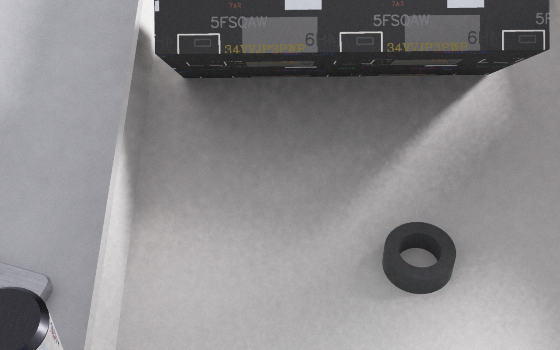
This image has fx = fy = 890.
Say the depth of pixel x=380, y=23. 0.636 m
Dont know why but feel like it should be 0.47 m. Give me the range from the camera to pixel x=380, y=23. 0.636 m
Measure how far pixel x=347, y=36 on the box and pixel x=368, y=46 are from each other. 0.016 m
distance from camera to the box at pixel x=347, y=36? 0.636 m
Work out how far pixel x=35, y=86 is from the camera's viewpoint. 0.822 m
